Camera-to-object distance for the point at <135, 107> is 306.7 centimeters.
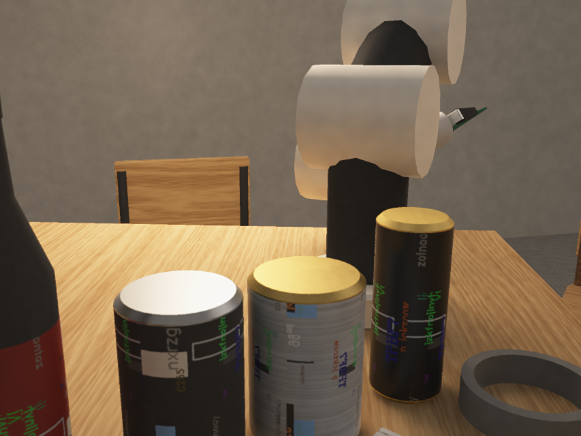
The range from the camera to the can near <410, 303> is 38.9 centimeters.
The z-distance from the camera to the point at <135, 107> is 306.7 centimeters.
